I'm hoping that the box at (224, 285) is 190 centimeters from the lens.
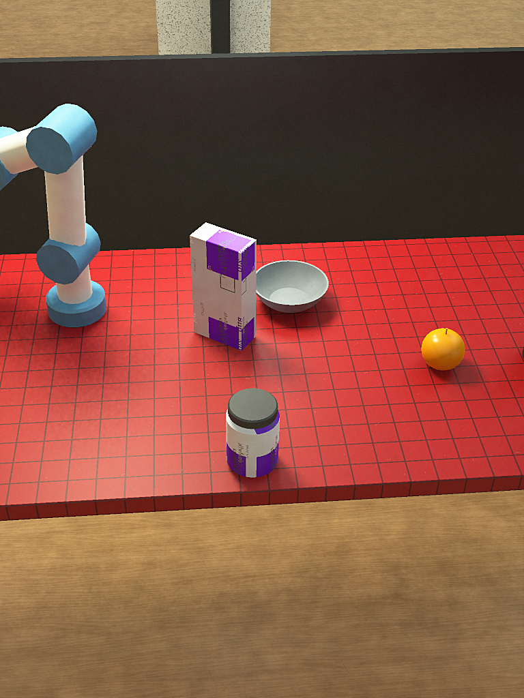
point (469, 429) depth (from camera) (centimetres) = 126.3
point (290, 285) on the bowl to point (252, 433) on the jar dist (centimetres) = 43.5
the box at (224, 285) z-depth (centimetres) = 132.7
